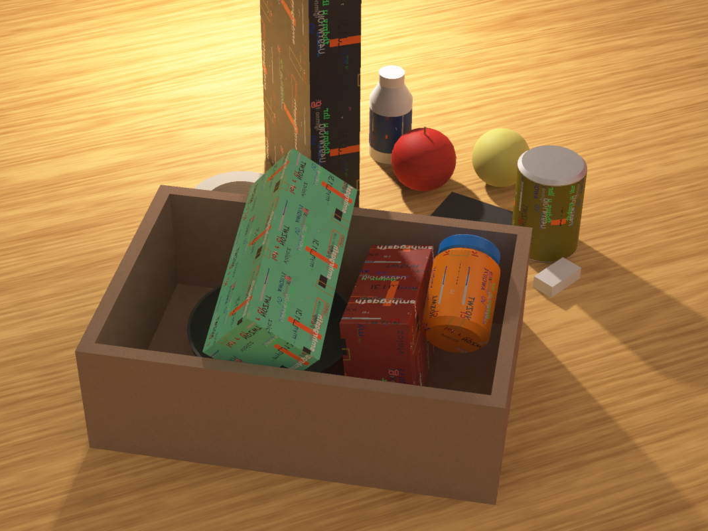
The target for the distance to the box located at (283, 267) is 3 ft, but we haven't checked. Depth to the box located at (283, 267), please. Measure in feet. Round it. About 4 ft.
